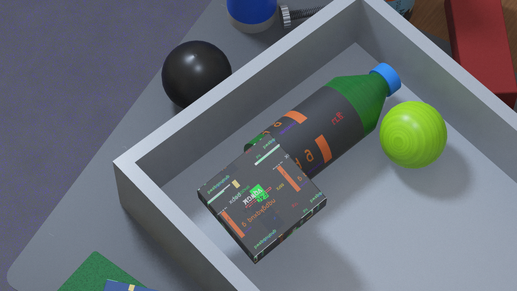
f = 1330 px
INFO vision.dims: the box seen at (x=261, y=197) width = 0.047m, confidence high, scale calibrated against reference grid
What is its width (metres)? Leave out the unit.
0.047
